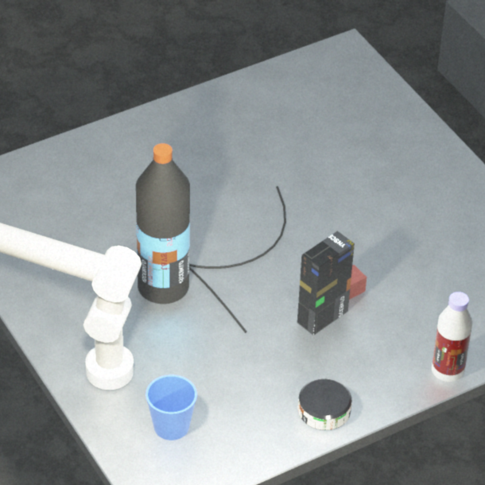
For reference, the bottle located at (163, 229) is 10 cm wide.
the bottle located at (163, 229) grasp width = 10 cm.
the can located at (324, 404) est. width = 10 cm.
